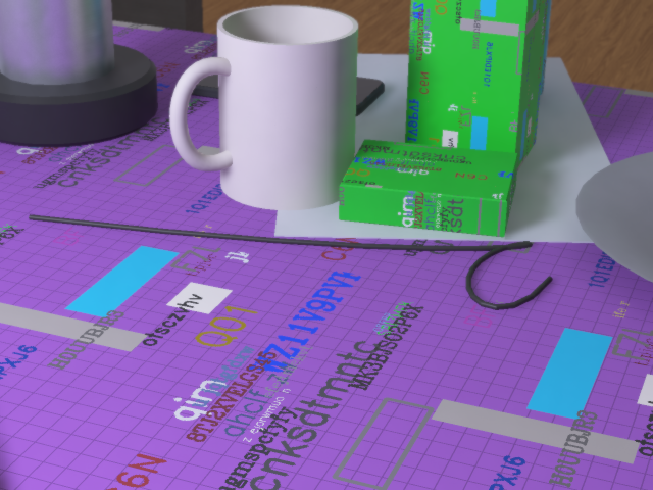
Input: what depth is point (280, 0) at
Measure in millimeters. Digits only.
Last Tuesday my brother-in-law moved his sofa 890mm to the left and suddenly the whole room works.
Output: 4154
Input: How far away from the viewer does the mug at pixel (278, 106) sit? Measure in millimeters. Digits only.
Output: 755
